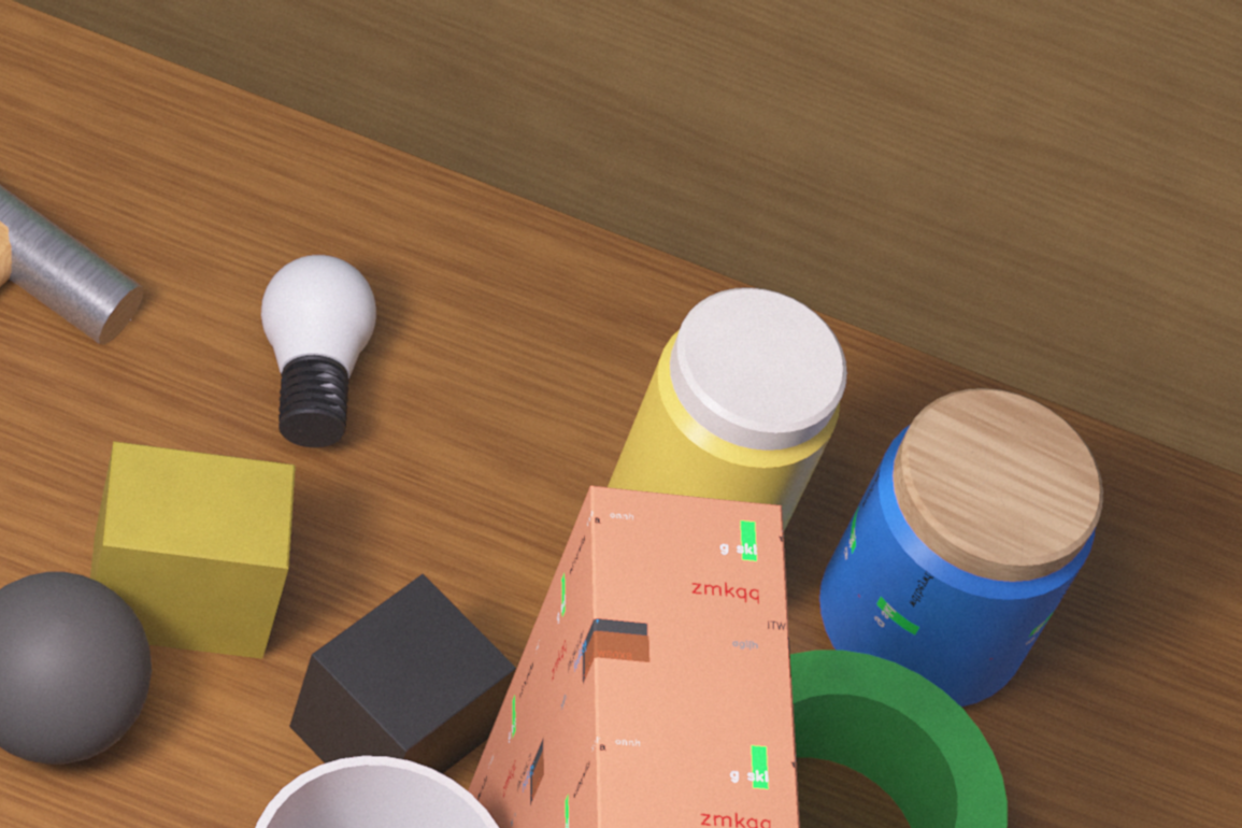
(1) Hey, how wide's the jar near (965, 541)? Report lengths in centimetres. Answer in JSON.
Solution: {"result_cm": 8}
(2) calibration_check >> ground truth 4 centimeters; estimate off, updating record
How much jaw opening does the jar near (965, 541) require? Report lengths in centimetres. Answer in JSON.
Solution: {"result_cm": 4}
